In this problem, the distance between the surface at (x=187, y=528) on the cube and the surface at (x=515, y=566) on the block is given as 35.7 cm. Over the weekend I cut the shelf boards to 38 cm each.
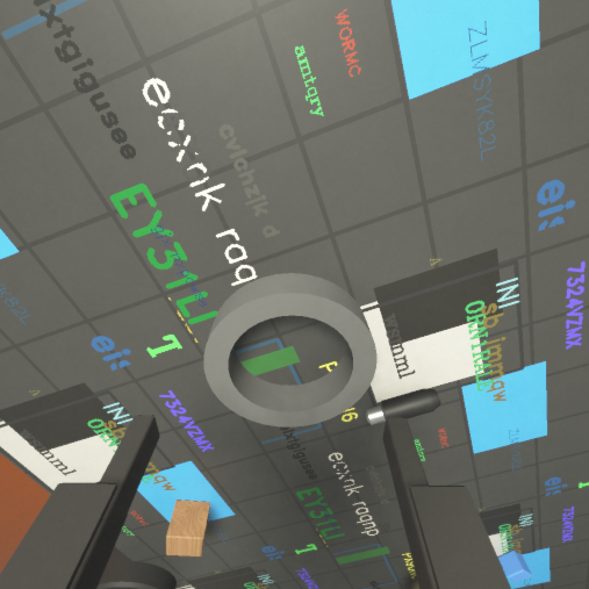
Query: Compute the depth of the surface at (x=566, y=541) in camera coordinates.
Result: 38.8 cm
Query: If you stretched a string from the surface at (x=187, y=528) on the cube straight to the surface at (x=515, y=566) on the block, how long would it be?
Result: 35.7 cm
